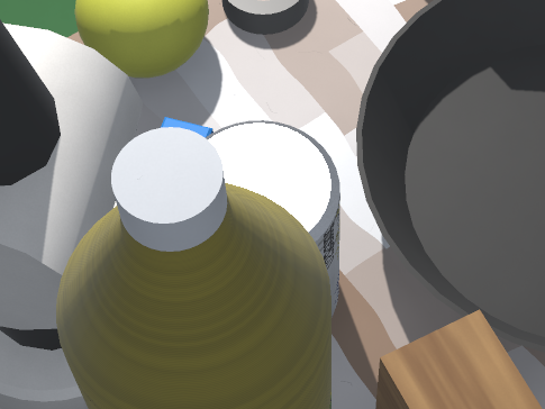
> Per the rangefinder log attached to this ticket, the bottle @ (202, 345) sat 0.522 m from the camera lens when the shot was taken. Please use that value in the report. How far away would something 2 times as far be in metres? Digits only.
1.044
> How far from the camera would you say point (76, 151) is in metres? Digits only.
0.726
